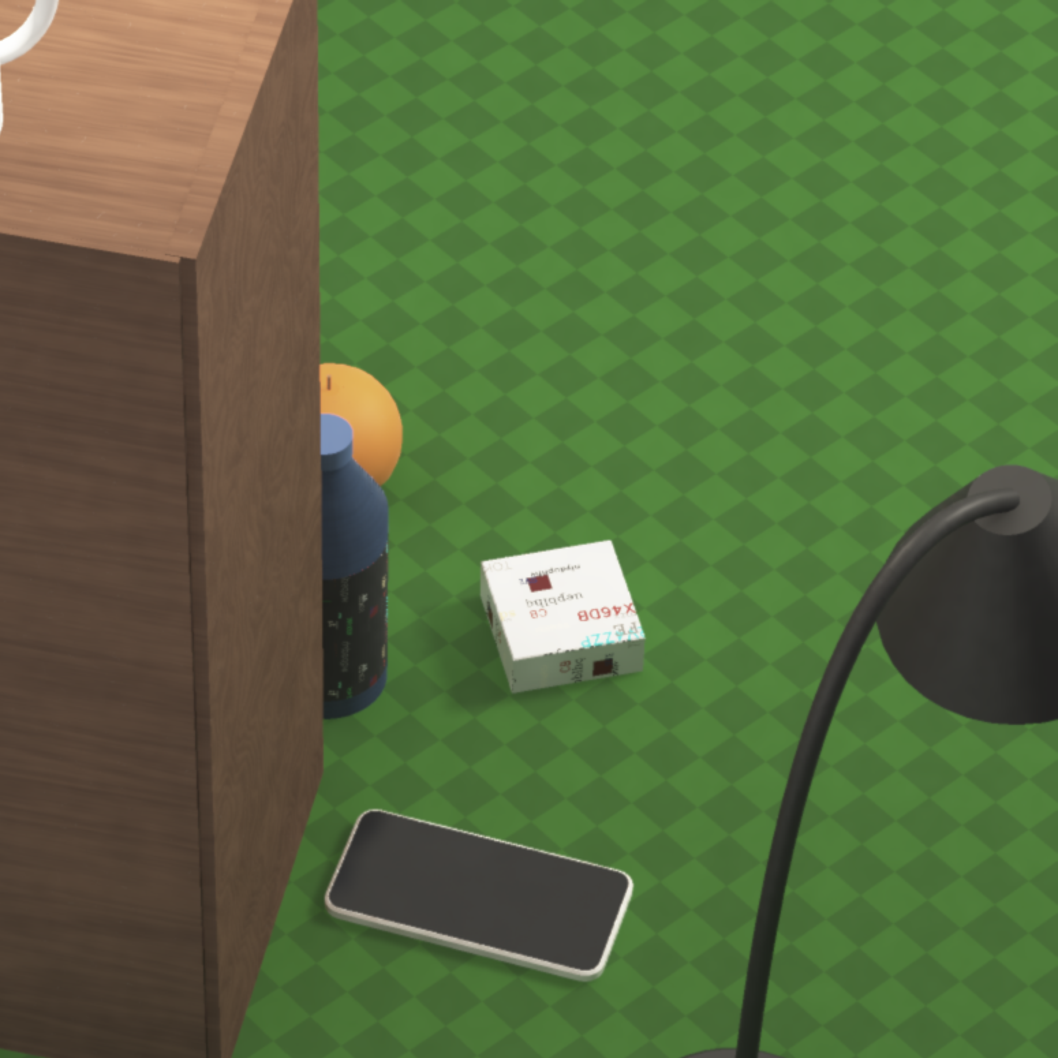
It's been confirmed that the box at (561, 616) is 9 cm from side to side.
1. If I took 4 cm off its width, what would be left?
That comes to 5 cm.
